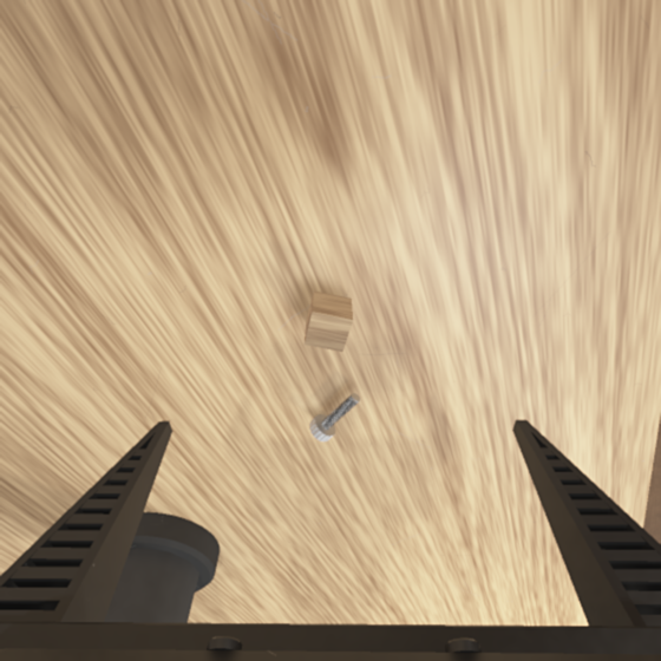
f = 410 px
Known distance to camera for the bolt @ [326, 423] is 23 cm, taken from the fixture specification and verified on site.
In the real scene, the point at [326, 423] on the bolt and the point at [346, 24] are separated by 18 cm, point to point.
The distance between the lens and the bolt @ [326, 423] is 23 cm.
